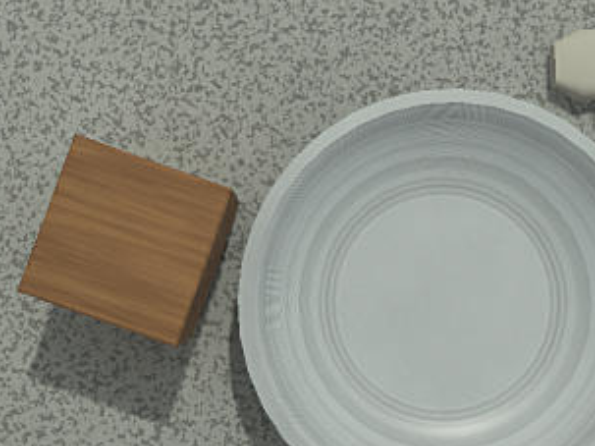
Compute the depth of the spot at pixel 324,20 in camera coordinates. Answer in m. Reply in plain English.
The spot at pixel 324,20 has a depth from the camera of 0.221 m.
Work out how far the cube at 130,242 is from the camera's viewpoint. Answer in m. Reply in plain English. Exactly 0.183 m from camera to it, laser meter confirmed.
Measured from the camera, the cube at 130,242 is 0.183 m away.
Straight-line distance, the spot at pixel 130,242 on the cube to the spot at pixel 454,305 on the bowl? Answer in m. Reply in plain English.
From the spot at pixel 130,242 on the cube to the spot at pixel 454,305 on the bowl it is 0.077 m.
